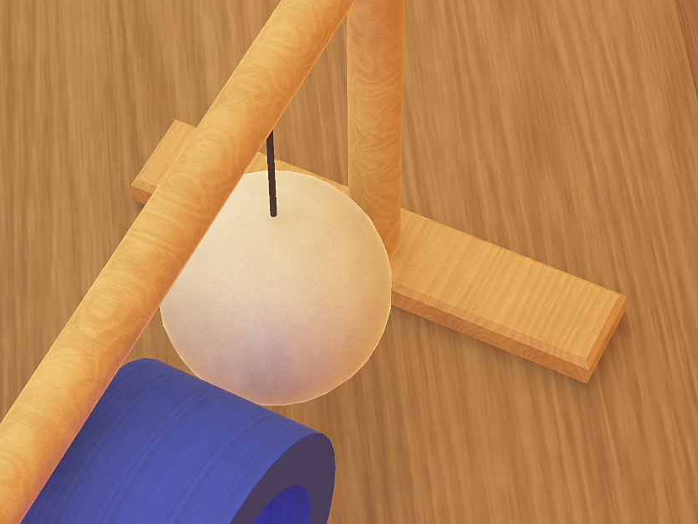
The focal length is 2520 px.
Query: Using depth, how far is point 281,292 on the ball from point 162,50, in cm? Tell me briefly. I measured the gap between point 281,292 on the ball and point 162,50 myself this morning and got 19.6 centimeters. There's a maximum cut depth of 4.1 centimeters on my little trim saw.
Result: It comes to 19.6 centimeters.
